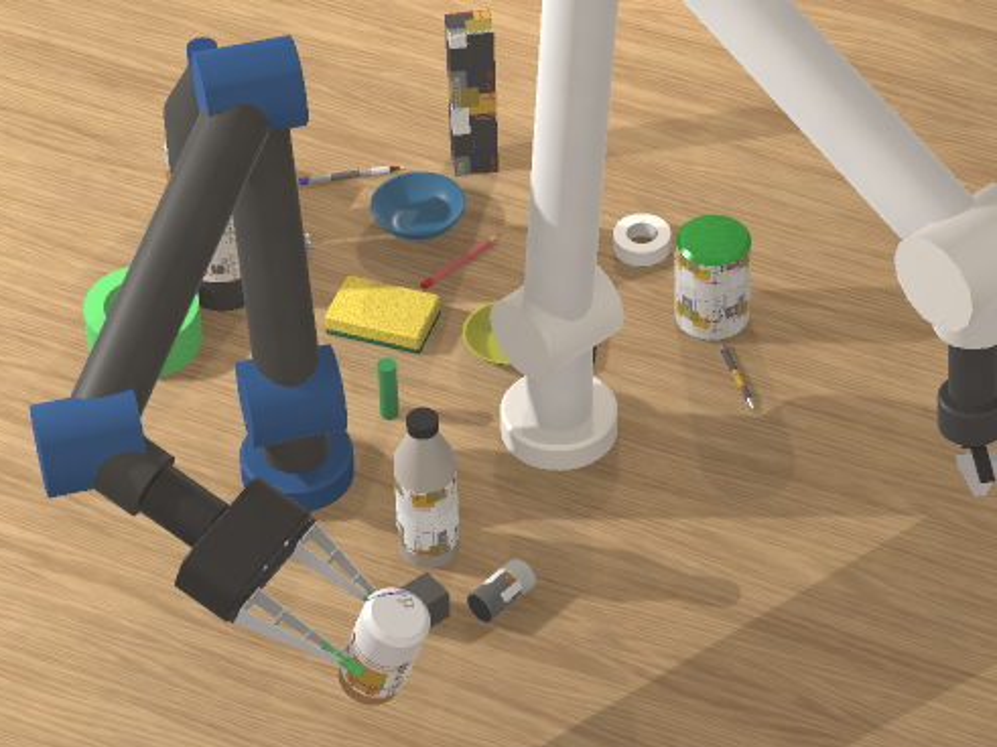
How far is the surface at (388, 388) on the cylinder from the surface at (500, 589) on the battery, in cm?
28 cm
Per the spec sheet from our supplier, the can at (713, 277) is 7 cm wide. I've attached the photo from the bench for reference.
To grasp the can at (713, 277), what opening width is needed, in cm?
7 cm
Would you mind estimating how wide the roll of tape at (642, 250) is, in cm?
5 cm
